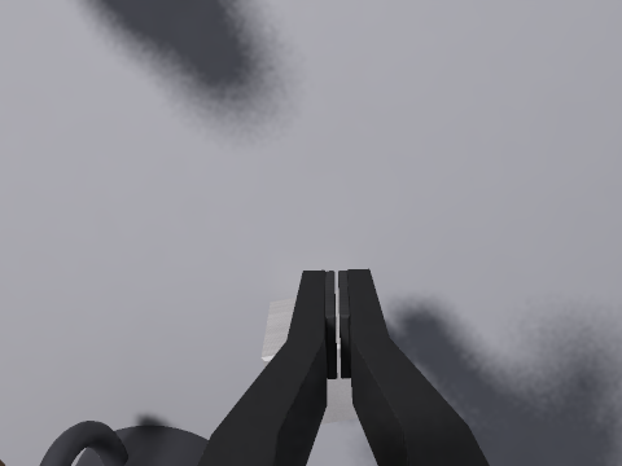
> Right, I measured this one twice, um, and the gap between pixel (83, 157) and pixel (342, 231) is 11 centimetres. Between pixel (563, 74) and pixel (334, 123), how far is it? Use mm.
91 mm
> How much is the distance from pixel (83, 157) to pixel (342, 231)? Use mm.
110 mm
